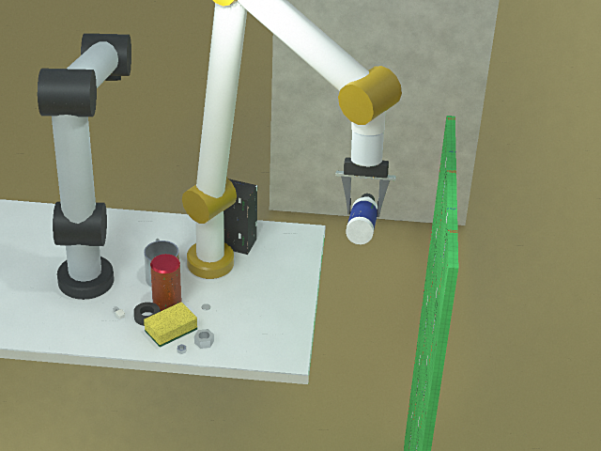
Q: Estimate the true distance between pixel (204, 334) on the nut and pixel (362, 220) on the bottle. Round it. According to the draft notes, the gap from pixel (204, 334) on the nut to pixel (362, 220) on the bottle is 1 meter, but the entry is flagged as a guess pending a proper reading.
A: 0.5 meters
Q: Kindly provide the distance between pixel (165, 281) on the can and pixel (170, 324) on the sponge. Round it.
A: 0.1 meters
